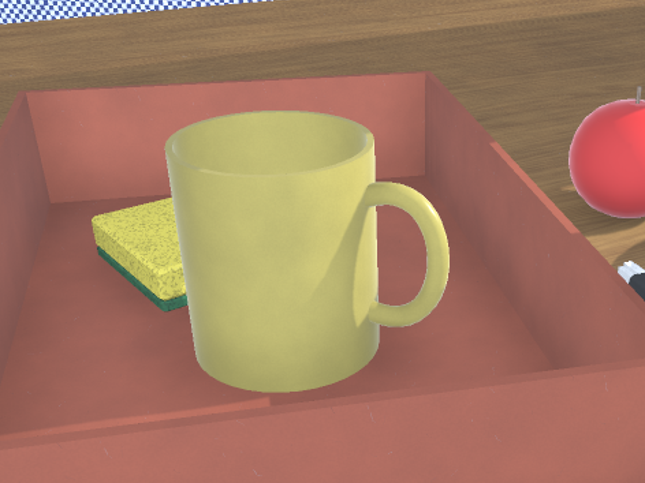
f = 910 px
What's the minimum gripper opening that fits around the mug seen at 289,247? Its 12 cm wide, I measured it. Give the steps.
Physical size = 12.0 cm (from the question)
There's nothing to calculate: the width is 12.0 cm.
